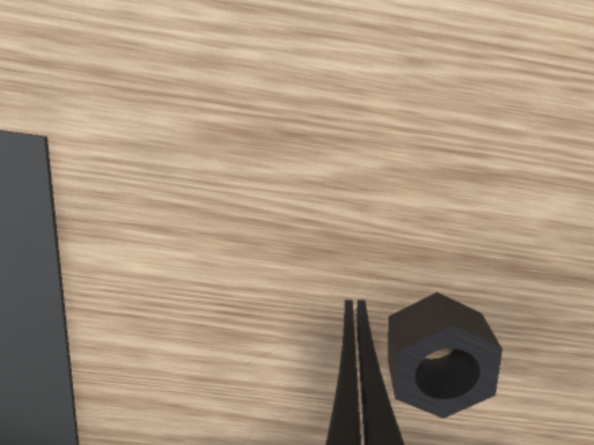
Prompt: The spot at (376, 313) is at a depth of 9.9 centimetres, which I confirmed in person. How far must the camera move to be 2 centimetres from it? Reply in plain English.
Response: That would be 7.9 centimetres.

